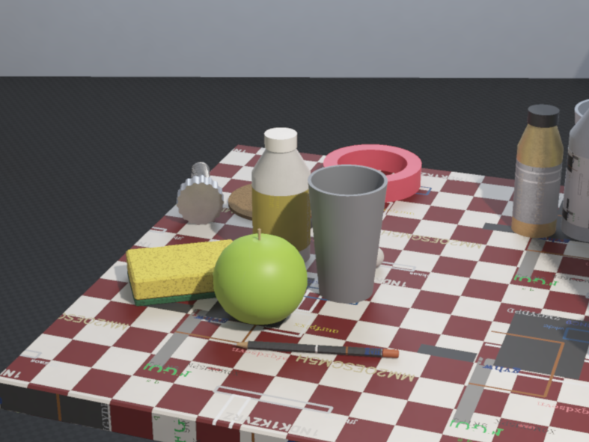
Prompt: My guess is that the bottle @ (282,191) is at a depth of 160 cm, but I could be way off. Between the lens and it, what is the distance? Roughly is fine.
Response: It's roughly 125 cm from the lens.

